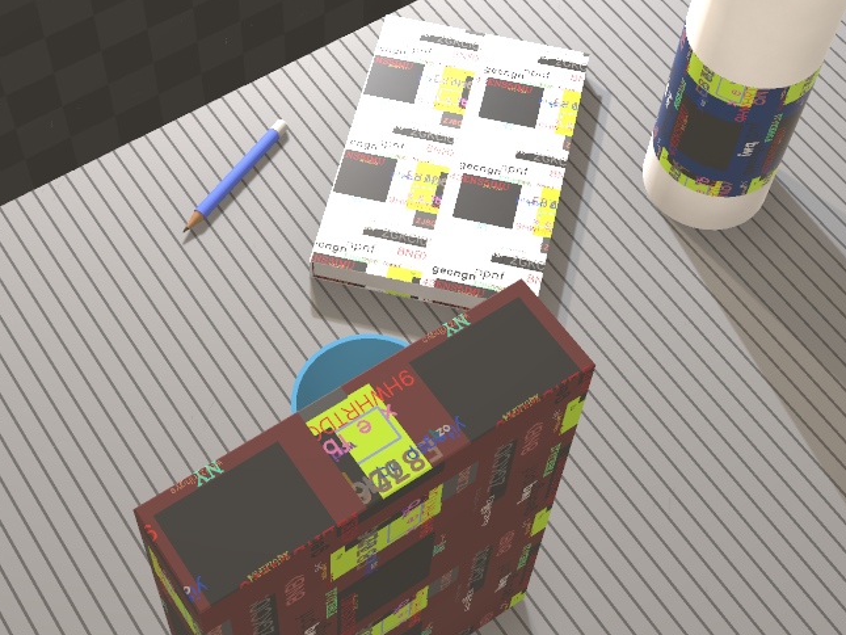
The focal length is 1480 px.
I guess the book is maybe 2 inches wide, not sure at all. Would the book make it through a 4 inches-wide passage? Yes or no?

No.

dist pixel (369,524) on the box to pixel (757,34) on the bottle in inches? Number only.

16

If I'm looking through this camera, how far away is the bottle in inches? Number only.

34

